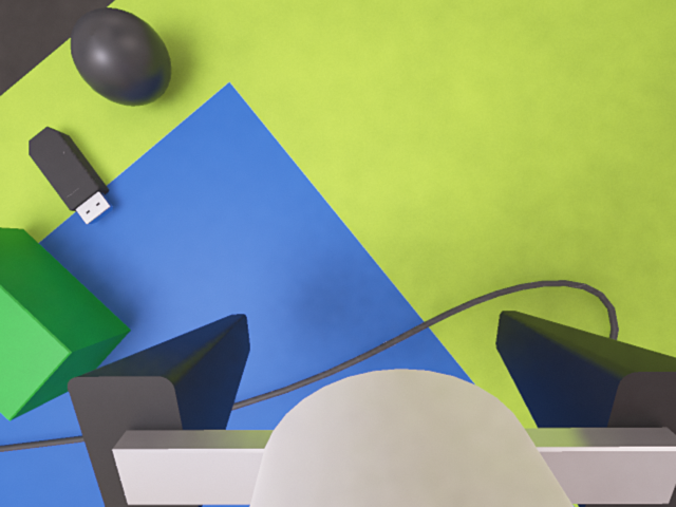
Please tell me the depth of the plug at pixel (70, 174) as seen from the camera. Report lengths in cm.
about 16.3 cm
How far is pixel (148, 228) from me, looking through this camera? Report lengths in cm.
about 17 cm
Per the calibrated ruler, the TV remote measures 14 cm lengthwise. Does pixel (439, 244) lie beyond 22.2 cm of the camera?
no
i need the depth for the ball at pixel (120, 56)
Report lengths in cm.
about 13.6 cm
